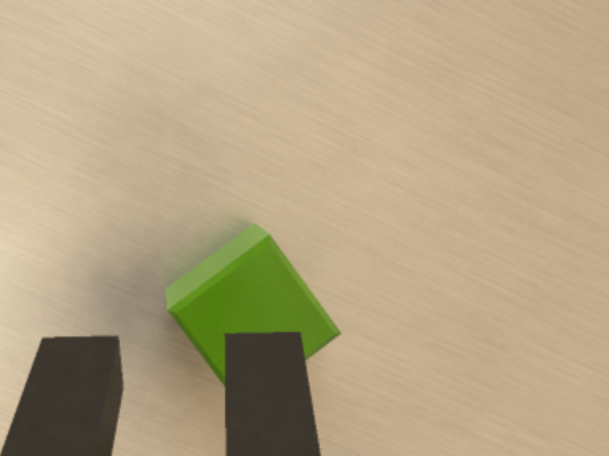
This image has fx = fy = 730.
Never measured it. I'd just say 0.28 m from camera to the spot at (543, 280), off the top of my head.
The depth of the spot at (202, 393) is 0.2 m.
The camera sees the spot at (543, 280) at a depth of 0.22 m.
